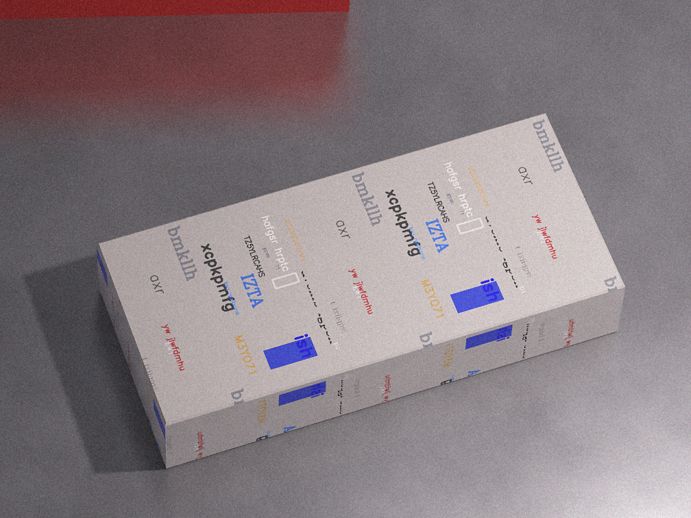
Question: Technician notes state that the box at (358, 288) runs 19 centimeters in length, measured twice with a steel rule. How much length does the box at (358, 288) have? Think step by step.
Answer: Real span ≈ 19.0 cm (as stated)
There's nothing to calculate: the length is 19.0 cm.
